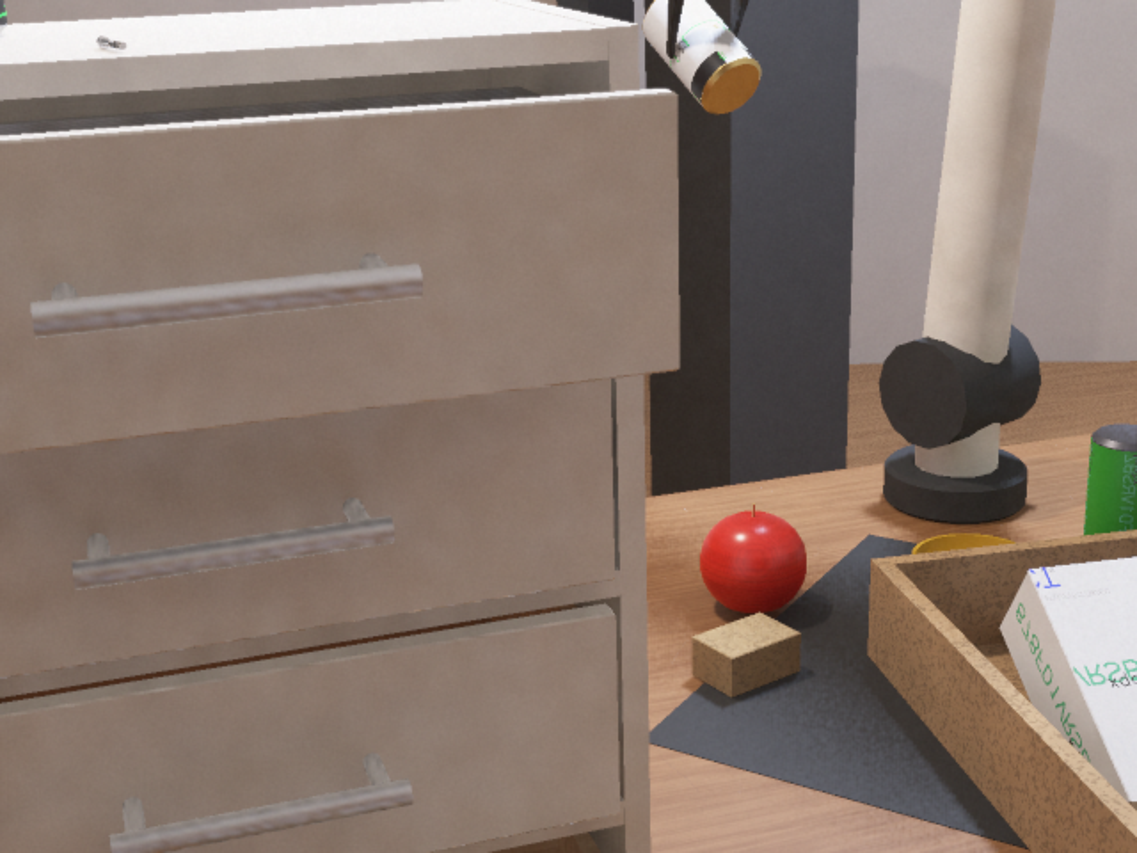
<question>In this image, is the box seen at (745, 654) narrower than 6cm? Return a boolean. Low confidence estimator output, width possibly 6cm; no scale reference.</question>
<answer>true</answer>
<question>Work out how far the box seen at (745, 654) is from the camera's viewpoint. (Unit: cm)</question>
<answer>The range from the camera to the box seen at (745, 654) is 112cm.</answer>
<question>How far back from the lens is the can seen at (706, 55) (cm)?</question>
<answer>The camera is separated from the can seen at (706, 55) by 154cm.</answer>
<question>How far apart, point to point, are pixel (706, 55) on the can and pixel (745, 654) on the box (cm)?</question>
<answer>As the crow flies, pixel (706, 55) on the can to pixel (745, 654) on the box is 66cm.</answer>
